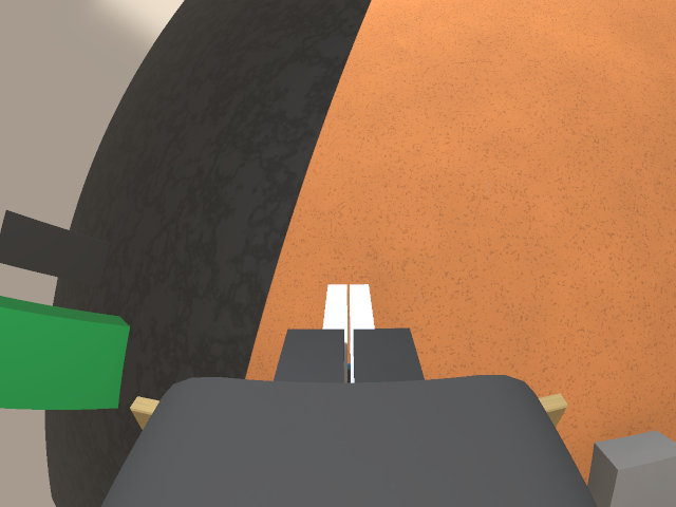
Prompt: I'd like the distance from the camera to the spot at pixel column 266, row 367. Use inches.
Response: 7.6 inches

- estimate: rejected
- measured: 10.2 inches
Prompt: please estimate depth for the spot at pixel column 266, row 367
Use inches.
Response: 10.2 inches

